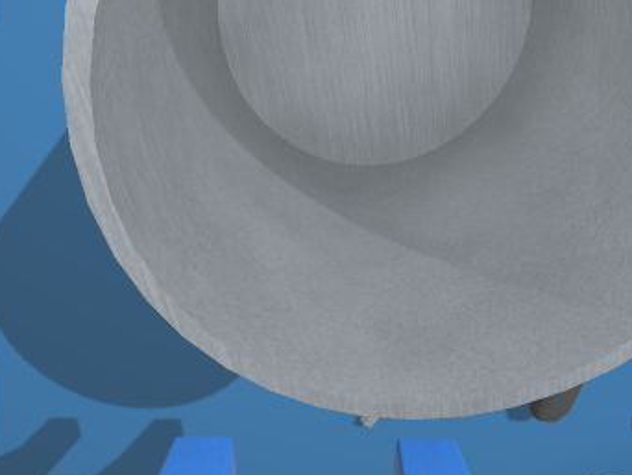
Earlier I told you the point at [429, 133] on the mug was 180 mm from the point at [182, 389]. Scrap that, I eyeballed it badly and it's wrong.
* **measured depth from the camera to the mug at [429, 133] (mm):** 171
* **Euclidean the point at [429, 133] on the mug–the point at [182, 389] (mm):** 131
